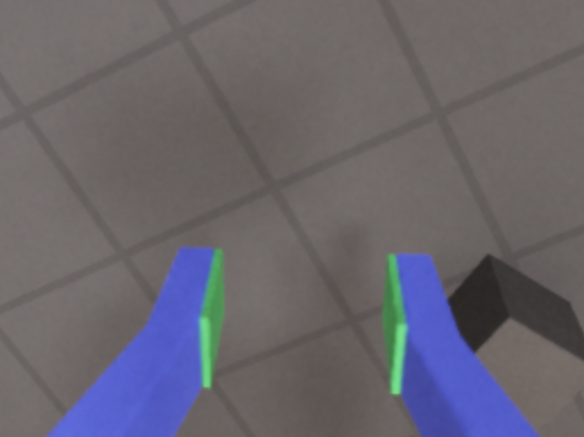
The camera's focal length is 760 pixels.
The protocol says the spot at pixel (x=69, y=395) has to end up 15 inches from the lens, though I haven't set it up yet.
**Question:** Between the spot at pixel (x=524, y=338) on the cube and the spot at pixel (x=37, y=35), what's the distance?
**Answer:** The distance from the spot at pixel (x=524, y=338) on the cube to the spot at pixel (x=37, y=35) is 6.1 inches.

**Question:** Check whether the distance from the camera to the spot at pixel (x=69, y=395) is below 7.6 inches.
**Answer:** no

